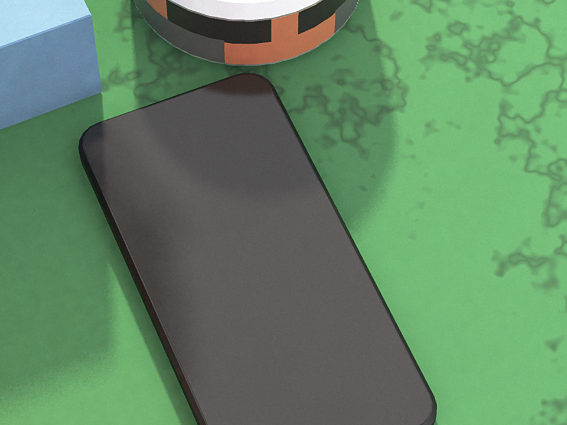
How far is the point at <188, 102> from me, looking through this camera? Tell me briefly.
The depth of the point at <188, 102> is 0.636 metres.
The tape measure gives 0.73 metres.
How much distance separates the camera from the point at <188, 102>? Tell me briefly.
The range from the camera to the point at <188, 102> is 0.73 metres.
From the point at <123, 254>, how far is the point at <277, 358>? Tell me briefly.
Between the point at <123, 254> and the point at <277, 358>, the distance is 0.073 metres.
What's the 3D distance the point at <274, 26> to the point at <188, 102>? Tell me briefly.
The 3D distance between the point at <274, 26> and the point at <188, 102> comes to 0.045 metres.
